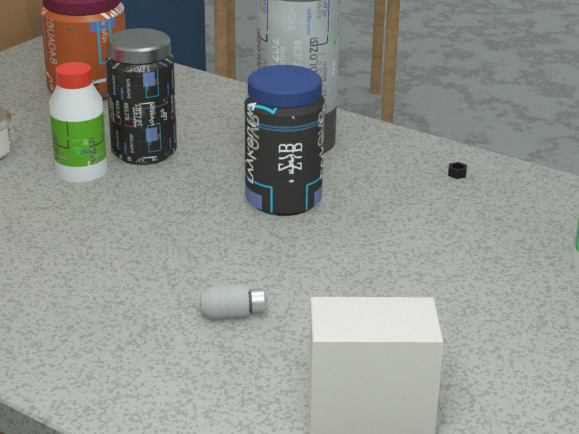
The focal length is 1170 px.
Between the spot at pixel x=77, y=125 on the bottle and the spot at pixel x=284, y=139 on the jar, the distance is 7.5 in.
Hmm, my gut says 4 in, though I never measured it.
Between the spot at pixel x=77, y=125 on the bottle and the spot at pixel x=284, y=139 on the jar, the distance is 7.5 in.
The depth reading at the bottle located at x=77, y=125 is 39.8 in.
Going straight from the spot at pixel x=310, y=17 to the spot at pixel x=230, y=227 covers 7.9 in.
